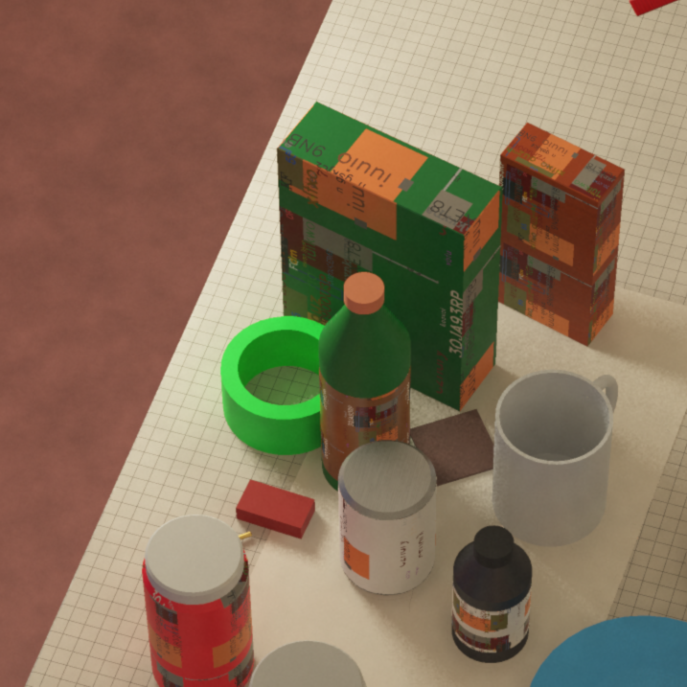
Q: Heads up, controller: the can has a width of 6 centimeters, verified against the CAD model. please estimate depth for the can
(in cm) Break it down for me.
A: True size ≈ 6.0 cm (from the question)
Endpoints: (339, 517), (435, 517)
Size in pixels = 435 − 339 = 96 px
Focal length ≈ 3390 px
Depth = focal length × true size ÷ size in pixels = 3390 × 6.0 ÷ 96 = 211.9 cm
